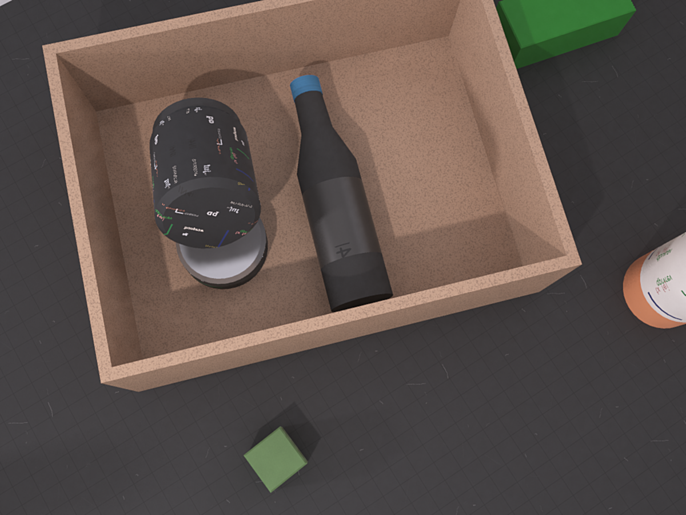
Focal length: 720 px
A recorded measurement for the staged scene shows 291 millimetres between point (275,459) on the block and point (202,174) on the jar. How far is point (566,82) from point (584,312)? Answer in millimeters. 284
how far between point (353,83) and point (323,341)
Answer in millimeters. 319
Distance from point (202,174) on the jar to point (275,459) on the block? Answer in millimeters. 291
